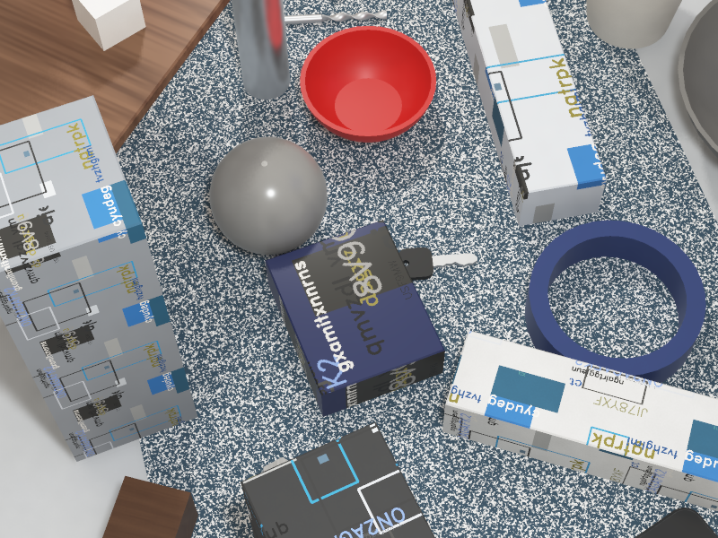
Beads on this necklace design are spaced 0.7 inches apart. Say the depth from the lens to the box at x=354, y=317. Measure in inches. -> 29.6 inches.
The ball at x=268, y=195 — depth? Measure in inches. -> 29.7 inches.
